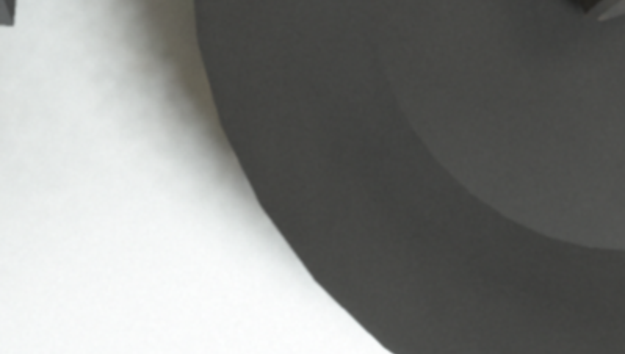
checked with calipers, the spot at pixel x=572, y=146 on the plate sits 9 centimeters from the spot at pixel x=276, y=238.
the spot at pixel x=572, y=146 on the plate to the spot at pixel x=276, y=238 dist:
9 centimeters
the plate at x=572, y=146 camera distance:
23.3 centimeters
